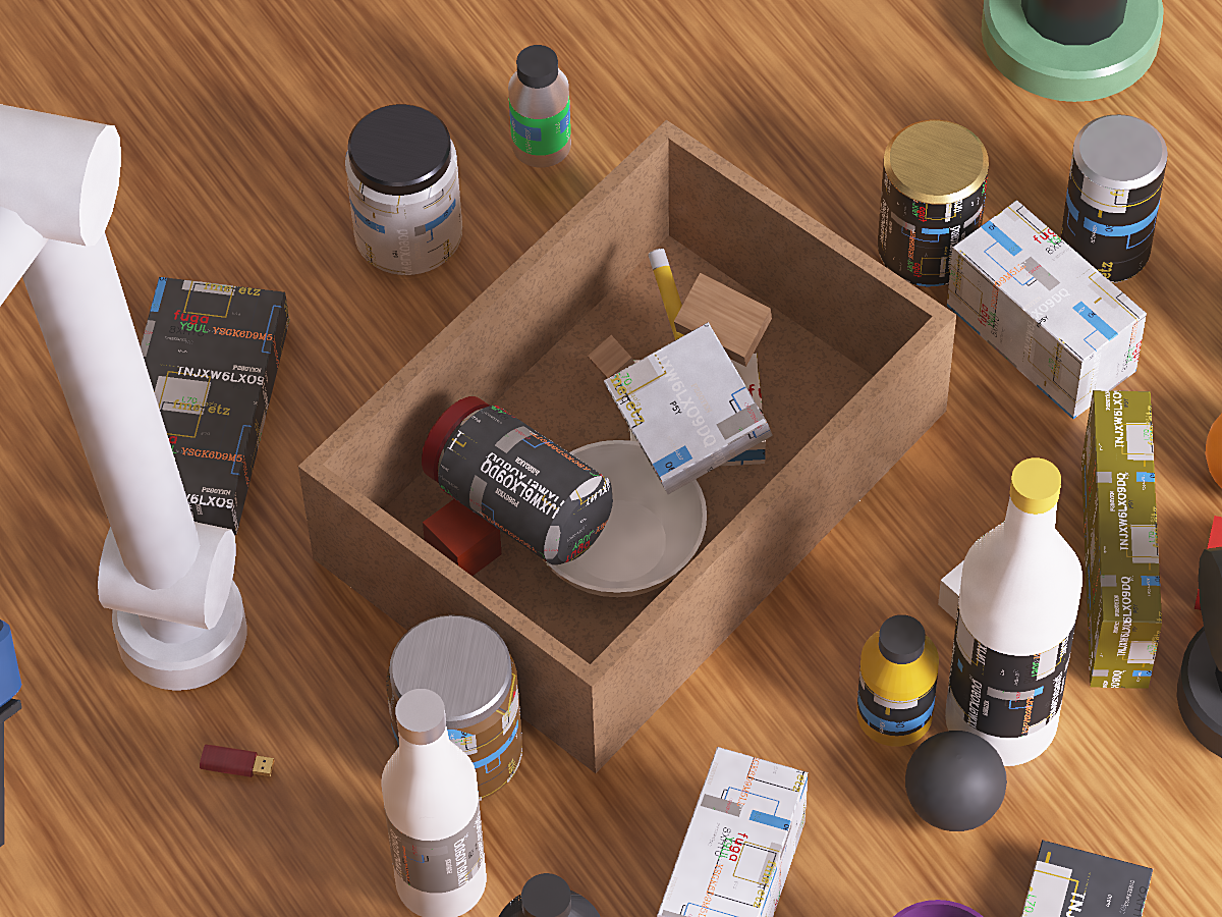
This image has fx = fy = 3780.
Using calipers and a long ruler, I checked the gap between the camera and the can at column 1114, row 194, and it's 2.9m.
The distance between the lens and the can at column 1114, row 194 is 2.9m.
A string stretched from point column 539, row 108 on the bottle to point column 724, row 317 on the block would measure 0.27m.
